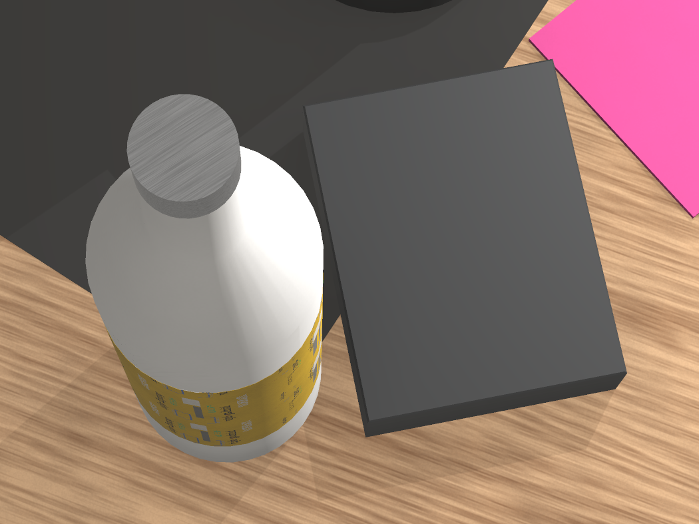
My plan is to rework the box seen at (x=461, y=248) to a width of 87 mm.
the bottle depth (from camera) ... 631 mm
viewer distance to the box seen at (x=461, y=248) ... 832 mm
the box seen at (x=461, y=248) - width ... 104 mm
